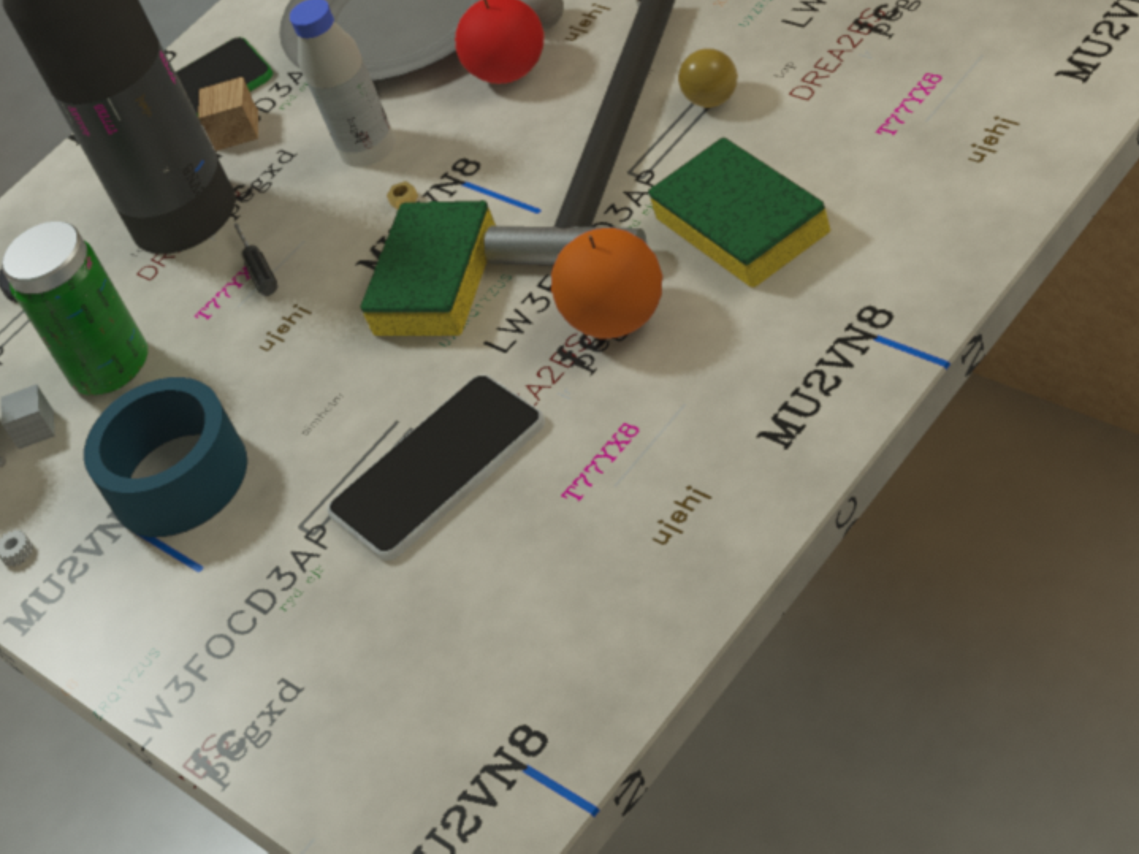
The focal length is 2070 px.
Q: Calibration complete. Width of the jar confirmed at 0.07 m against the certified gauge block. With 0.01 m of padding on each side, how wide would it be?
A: 0.09 m
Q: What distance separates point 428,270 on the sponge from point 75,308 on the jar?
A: 0.28 m
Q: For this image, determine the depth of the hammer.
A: 1.68 m
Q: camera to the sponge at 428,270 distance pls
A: 1.63 m
